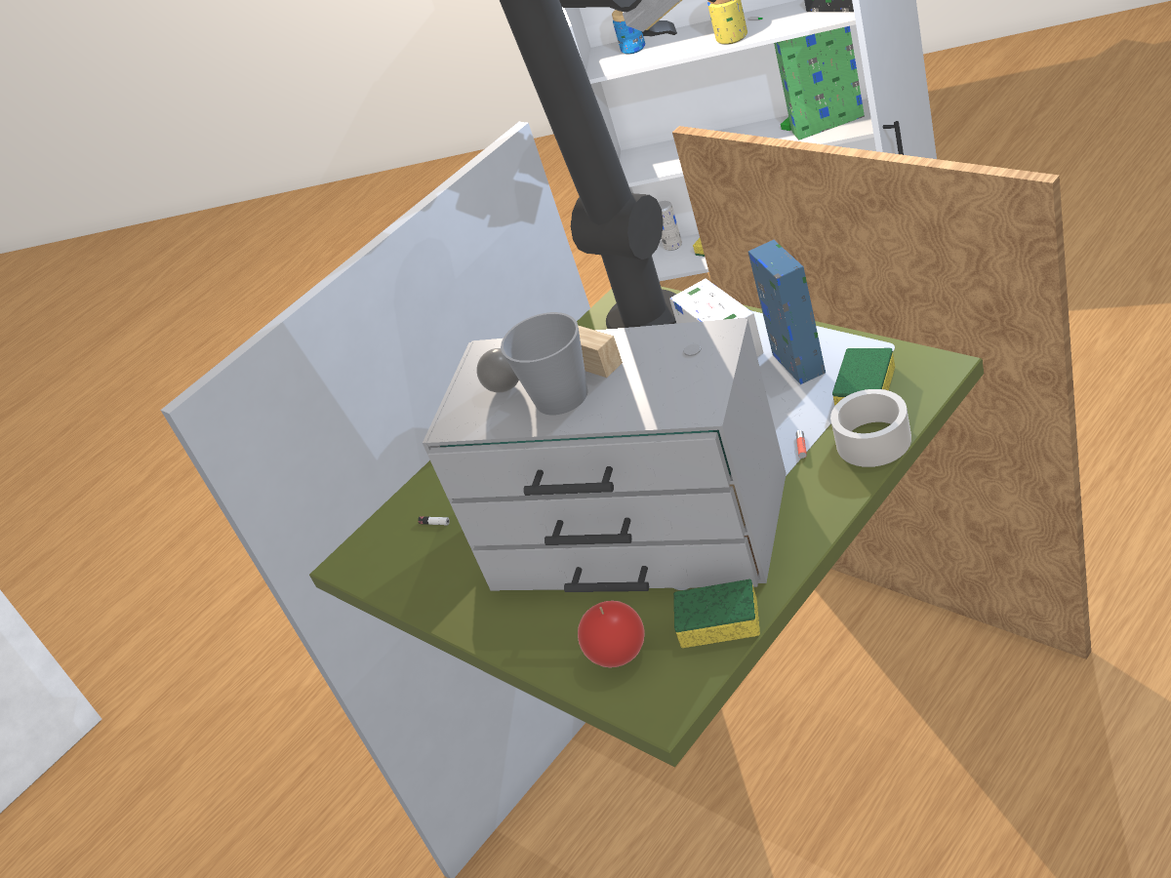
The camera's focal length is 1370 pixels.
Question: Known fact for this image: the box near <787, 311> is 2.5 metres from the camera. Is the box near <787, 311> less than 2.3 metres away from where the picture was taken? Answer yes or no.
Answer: No.

